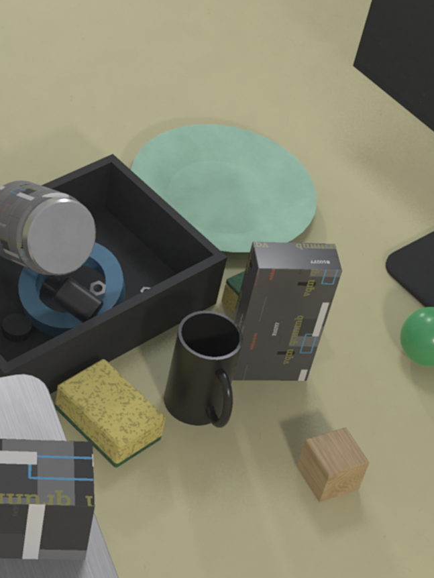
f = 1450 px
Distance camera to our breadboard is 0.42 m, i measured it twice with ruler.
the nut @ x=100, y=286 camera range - 1.553 m
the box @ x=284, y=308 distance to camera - 1.492 m
